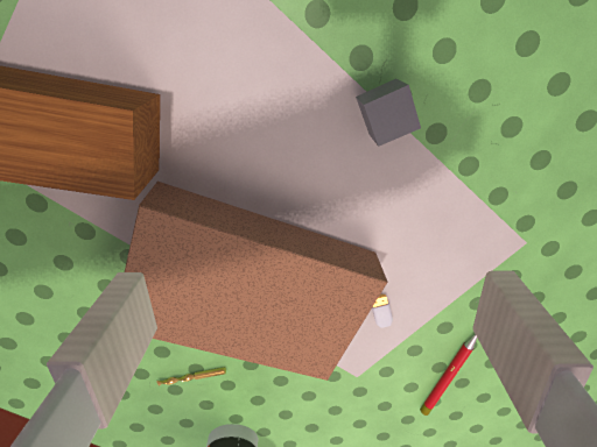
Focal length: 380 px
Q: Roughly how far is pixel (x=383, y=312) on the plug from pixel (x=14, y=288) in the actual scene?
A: 12.9 in
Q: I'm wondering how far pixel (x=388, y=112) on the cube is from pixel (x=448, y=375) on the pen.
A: 11.5 in
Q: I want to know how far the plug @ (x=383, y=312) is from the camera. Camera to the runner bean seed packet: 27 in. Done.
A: 13.6 in
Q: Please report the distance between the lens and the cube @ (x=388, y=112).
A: 9.4 in
